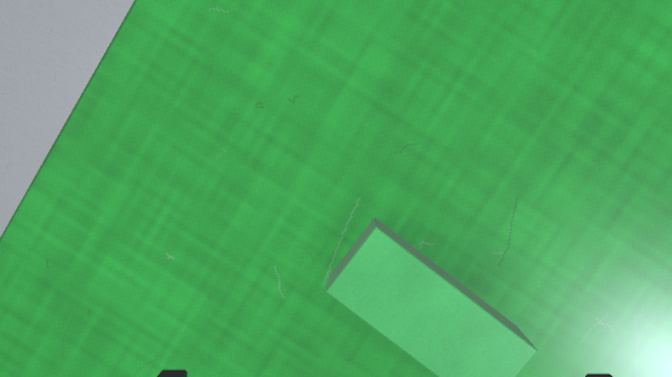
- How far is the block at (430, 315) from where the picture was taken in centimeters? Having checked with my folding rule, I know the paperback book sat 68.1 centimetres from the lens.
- It's about 20.8 centimetres away.
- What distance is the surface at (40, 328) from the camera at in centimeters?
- The camera is 24.8 centimetres from the surface at (40, 328).
